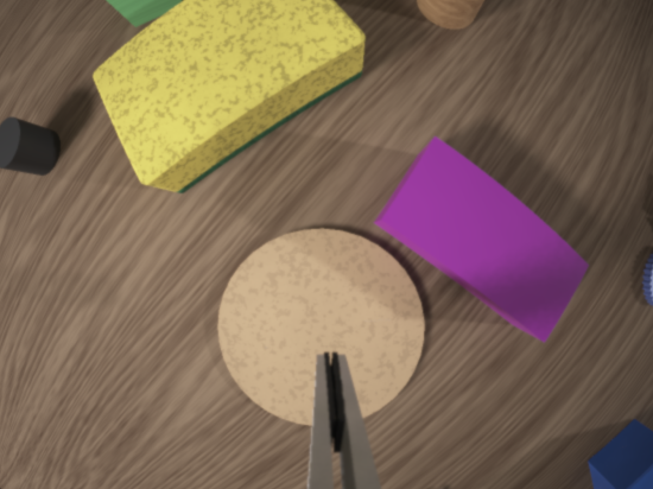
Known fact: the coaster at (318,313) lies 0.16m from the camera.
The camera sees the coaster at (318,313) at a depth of 0.16m.
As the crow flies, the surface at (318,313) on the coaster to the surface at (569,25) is 0.23m.
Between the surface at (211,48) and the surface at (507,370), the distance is 0.21m.
